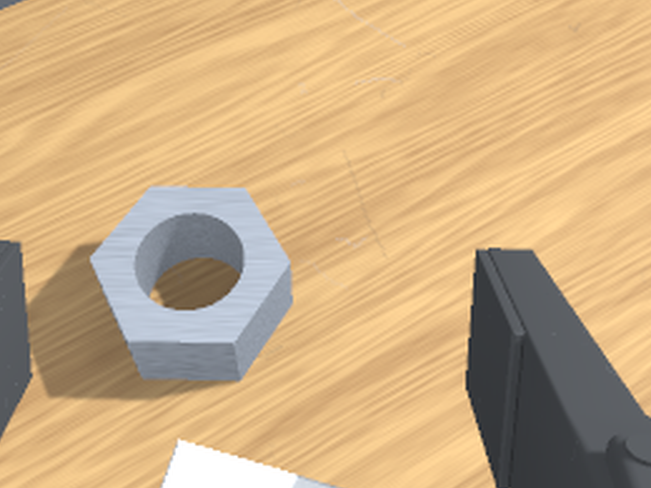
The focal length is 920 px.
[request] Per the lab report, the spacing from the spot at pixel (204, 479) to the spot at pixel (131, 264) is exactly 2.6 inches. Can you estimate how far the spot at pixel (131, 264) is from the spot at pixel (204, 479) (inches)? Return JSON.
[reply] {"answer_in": 2.6}
